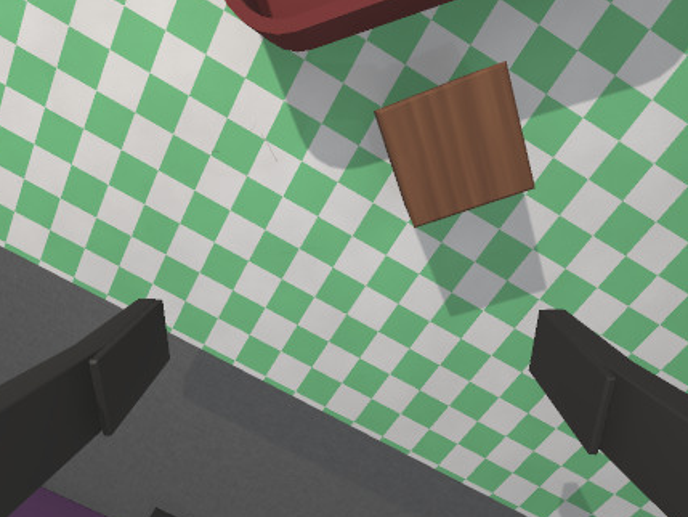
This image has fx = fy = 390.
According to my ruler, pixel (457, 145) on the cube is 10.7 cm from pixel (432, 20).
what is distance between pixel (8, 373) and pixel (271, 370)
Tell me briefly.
Straight line: 182 cm.
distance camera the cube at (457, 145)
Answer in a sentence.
The camera is 22.3 cm from the cube at (457, 145).
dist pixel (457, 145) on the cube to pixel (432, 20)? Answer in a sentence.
No need to estimate: it's 10.7 cm.
